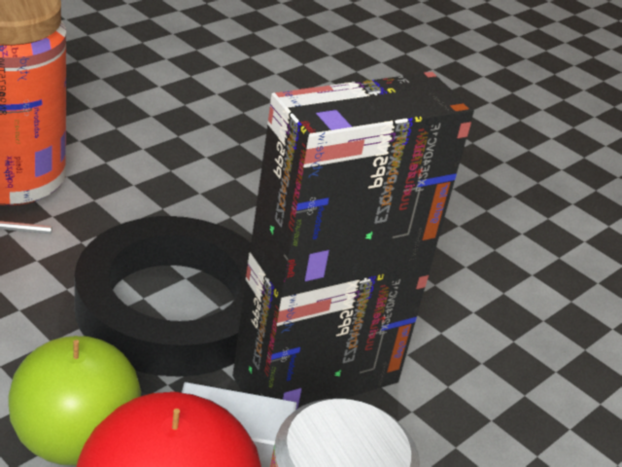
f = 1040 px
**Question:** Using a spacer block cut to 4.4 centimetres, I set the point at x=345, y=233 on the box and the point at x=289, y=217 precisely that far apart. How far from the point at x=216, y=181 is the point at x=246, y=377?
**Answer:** 27.5 centimetres

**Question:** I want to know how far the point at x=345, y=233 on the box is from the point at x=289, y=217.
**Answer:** 4.4 centimetres

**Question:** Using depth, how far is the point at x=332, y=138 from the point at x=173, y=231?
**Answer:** I get 28.3 centimetres.

